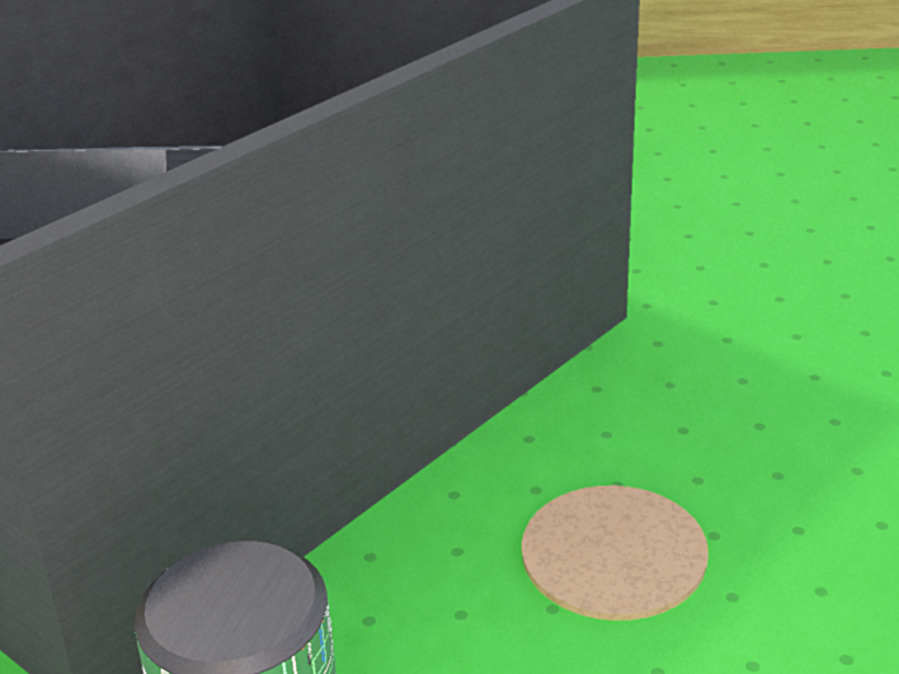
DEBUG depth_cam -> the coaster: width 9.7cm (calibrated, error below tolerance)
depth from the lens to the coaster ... 71.2cm
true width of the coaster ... 9.7cm
